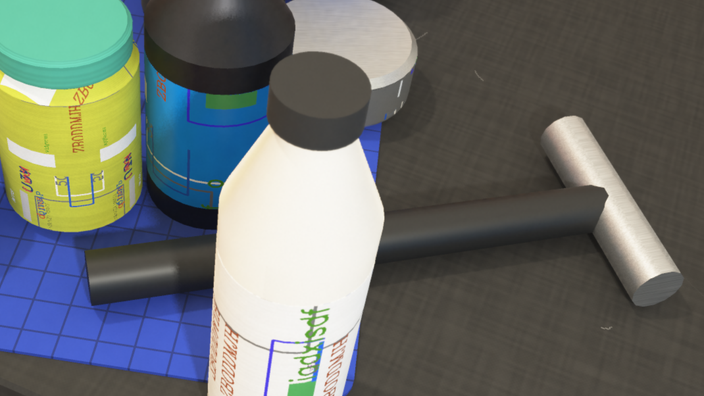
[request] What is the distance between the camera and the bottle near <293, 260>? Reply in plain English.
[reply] The distance between the lens and the bottle near <293, 260> is 31 cm.
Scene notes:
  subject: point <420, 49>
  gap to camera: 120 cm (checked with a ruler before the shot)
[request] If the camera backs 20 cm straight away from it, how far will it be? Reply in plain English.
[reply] That would be 140 cm.
